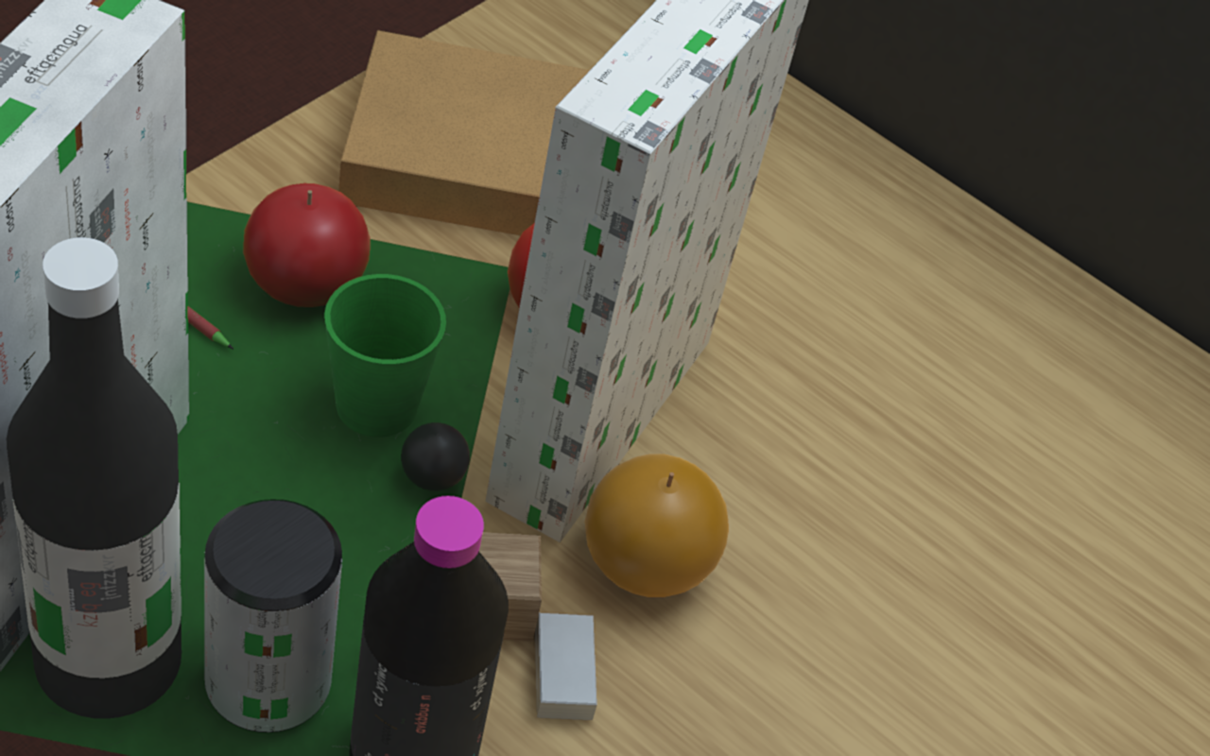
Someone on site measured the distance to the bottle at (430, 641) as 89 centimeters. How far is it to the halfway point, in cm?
44.5 centimeters
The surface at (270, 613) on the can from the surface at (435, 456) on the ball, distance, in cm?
20.1 centimeters
